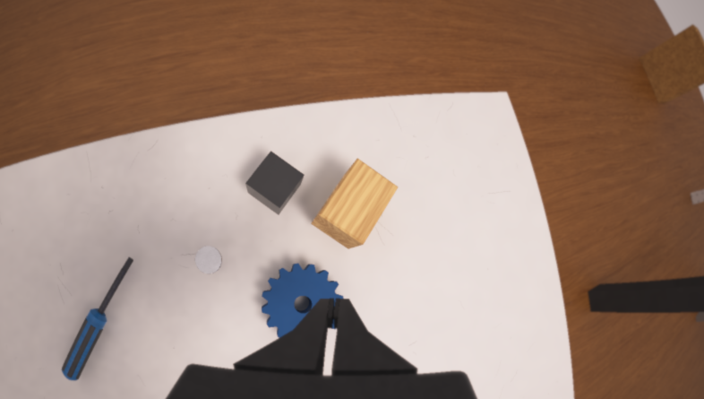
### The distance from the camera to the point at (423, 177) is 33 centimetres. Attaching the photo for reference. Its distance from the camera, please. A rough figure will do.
33 centimetres.

